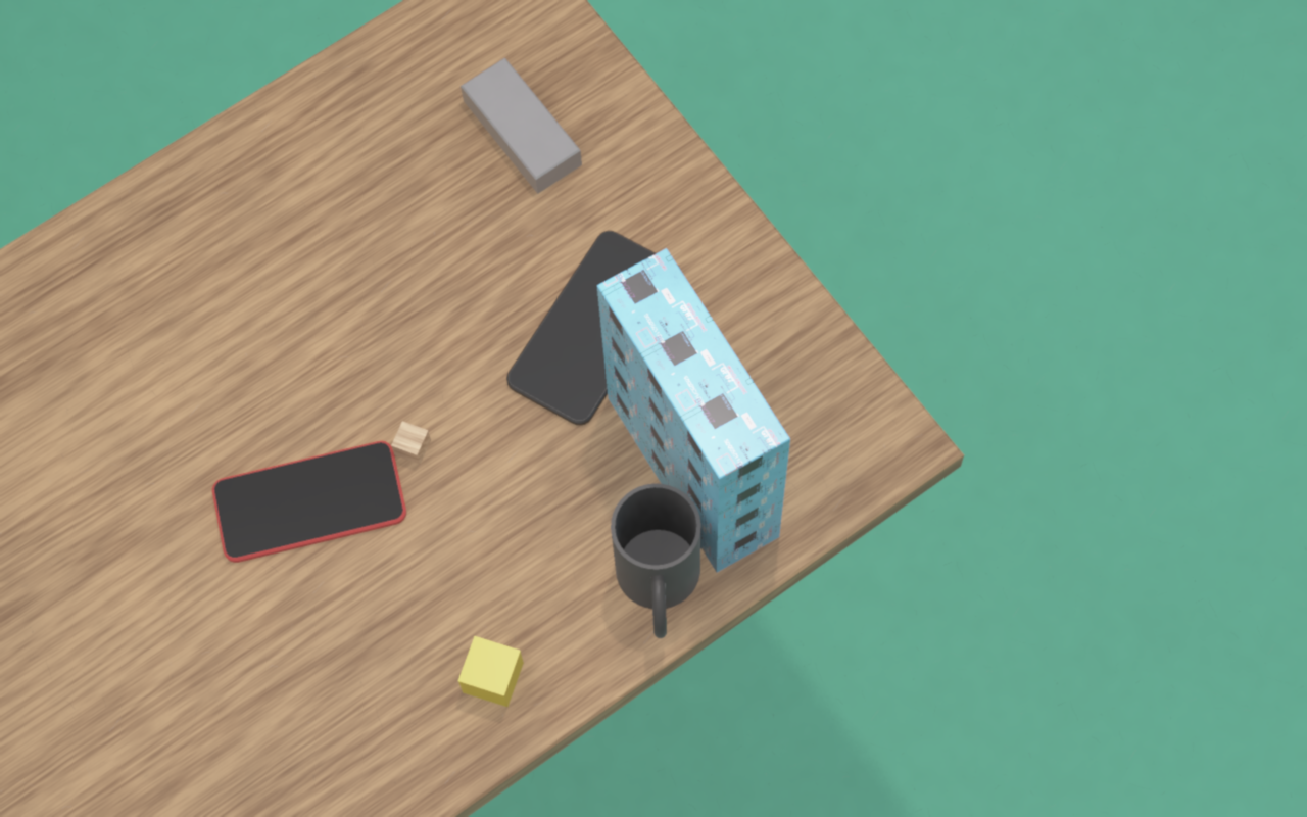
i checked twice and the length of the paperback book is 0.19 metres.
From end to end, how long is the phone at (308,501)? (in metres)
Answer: 0.14
